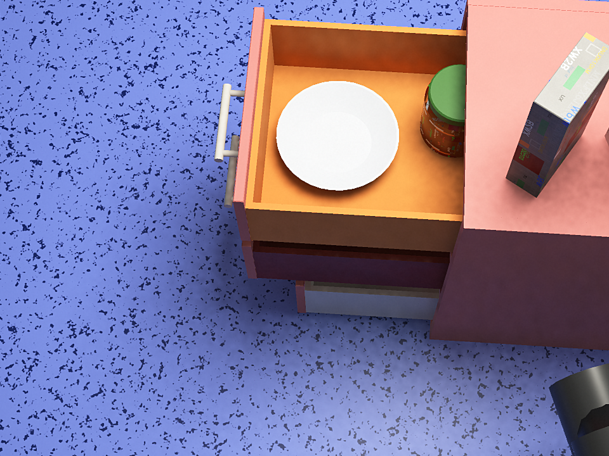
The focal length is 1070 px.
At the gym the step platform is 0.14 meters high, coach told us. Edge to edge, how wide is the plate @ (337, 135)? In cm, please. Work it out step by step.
Distance ≈ 134.0 cm
Opposite edges: (276, 135), (398, 135)
Size in pixels = 398 - 276 = 122 px
True size = distance * size in pixels / focal length = 134.0 * 122 / 1070 = 15.3 cm
